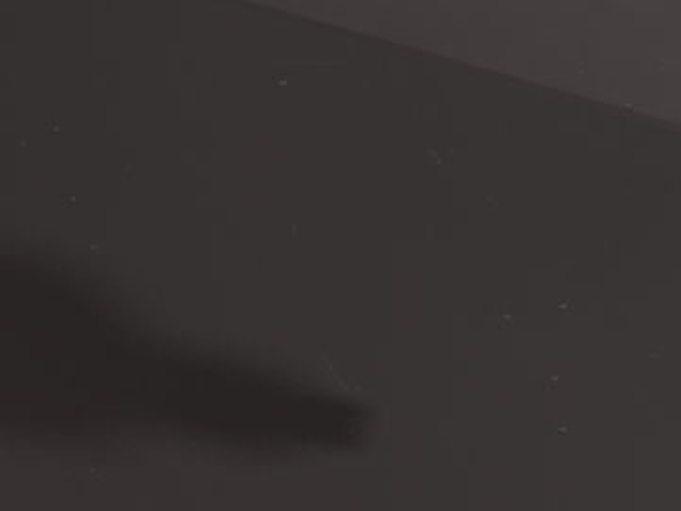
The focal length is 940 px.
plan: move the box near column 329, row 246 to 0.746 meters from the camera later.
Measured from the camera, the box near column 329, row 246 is 0.152 meters away.
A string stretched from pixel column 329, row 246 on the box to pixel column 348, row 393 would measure 0.031 meters.
